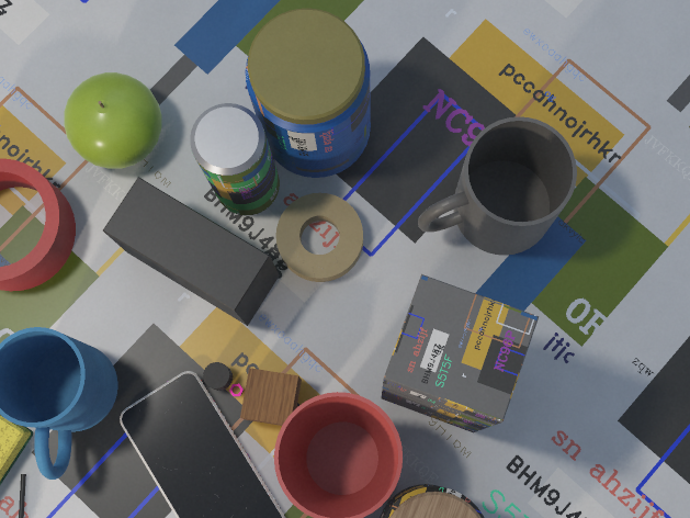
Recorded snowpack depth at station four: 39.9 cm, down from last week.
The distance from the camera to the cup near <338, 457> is 86.8 cm.
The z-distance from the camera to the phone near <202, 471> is 86.4 cm.
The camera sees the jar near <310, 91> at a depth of 77.1 cm.
